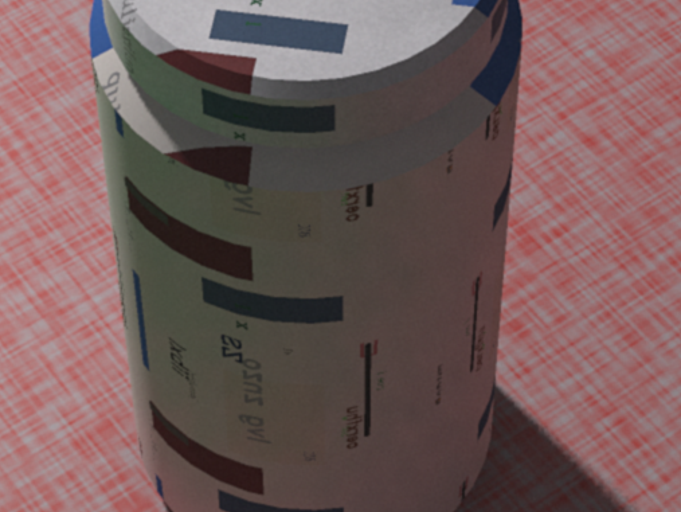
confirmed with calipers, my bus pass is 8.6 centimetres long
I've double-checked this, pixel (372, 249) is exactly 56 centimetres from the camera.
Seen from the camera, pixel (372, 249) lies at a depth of 56 centimetres.
